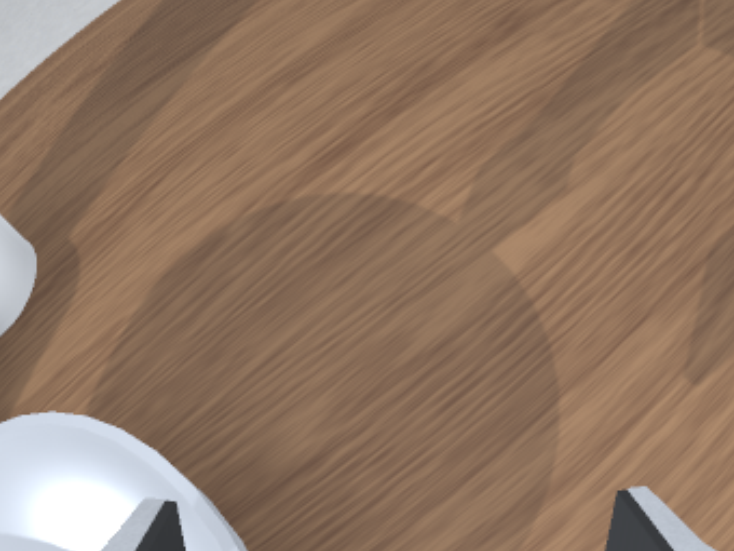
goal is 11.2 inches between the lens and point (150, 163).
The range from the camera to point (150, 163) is 8.6 inches.
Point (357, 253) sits 6.8 inches from the camera.
